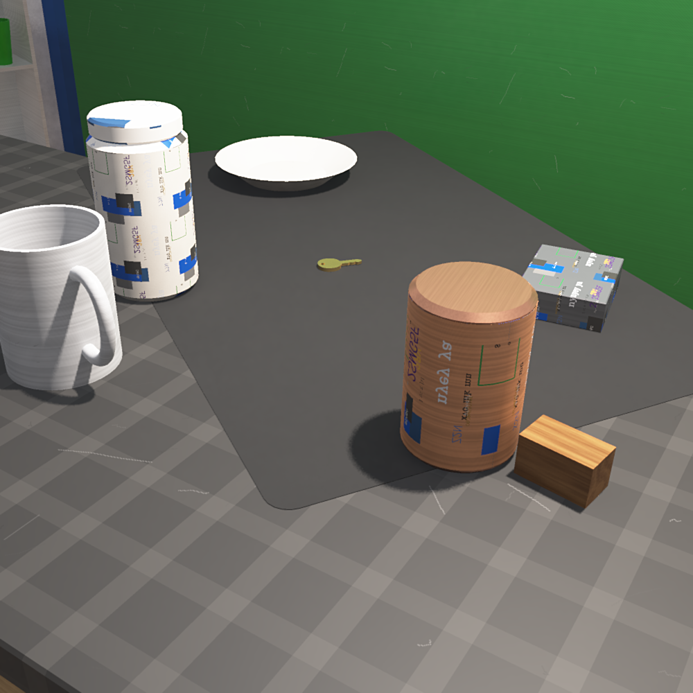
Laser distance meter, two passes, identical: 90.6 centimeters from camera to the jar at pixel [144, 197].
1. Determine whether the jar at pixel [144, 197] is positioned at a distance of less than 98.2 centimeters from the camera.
yes
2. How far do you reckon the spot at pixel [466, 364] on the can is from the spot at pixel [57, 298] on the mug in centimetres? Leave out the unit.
37.4
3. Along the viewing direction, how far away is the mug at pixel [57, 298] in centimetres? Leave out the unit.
77.3
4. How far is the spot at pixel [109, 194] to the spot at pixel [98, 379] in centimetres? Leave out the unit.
20.7
